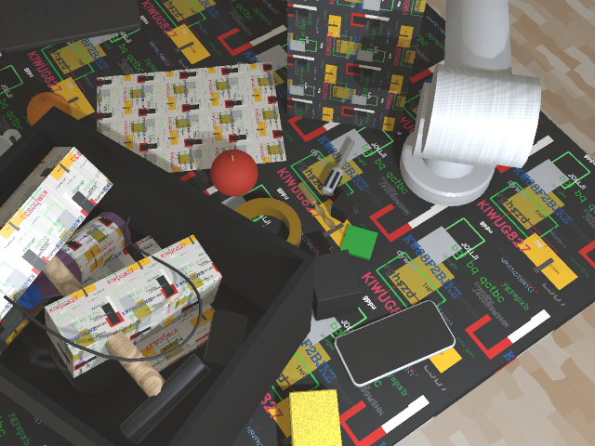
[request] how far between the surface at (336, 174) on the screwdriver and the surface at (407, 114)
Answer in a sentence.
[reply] The segment joining the surface at (336, 174) on the screwdriver and the surface at (407, 114) has a length of 0.183 metres.
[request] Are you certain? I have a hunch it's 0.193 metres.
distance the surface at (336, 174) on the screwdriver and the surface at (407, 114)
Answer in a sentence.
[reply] Between the surface at (336, 174) on the screwdriver and the surface at (407, 114), the distance is 0.183 metres.
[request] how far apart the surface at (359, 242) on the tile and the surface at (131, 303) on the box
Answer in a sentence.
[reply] Going straight from the surface at (359, 242) on the tile to the surface at (131, 303) on the box covers 0.385 metres.
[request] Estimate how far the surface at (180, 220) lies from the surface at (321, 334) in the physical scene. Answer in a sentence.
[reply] From the surface at (321, 334) to the surface at (180, 220) it is 0.252 metres.
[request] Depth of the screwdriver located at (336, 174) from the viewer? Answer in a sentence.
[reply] Along the camera's viewing axis, the screwdriver located at (336, 174) is 1.167 metres out.
